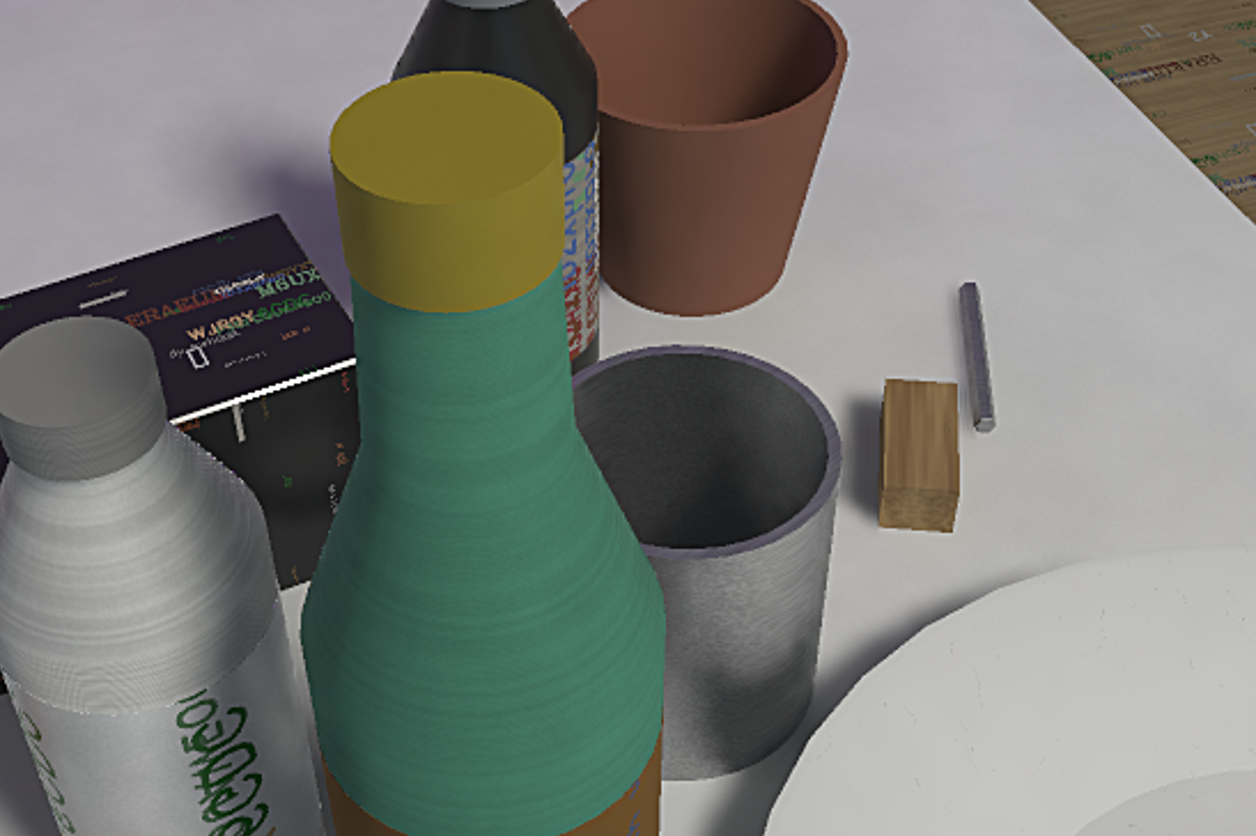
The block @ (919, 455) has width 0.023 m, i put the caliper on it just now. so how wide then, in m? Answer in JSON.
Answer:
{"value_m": 0.023}
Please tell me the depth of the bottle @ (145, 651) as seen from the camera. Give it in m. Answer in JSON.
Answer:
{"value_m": 0.373}
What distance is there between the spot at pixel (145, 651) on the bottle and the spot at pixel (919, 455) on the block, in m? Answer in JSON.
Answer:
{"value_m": 0.266}
